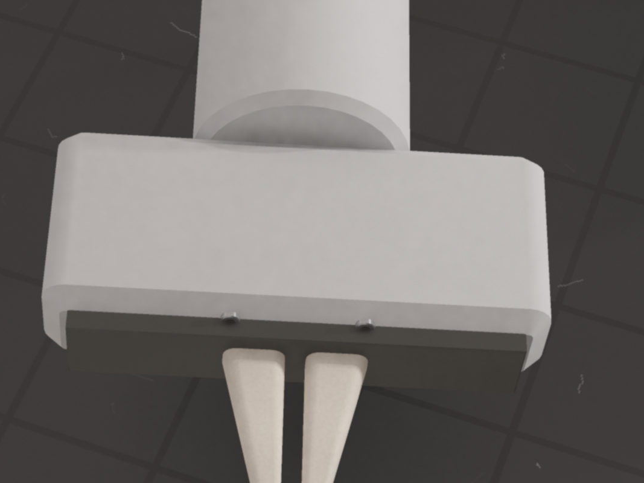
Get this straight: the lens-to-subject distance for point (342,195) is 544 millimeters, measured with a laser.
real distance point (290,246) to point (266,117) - 37 millimeters.
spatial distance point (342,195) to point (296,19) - 51 millimeters.
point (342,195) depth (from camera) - 544 millimeters.
